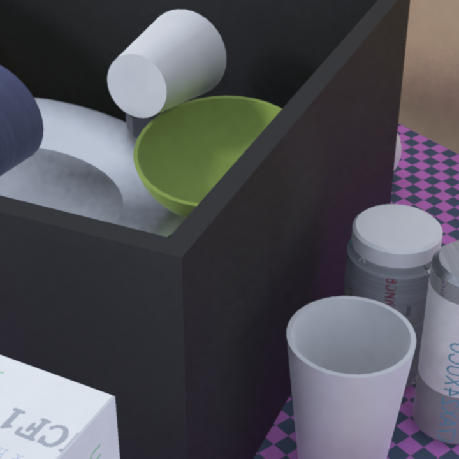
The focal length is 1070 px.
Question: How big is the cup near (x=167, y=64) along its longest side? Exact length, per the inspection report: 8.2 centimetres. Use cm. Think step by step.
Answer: Physical size = 8.2 cm (as stated)
There's nothing to calculate: the length is 8.2 cm.
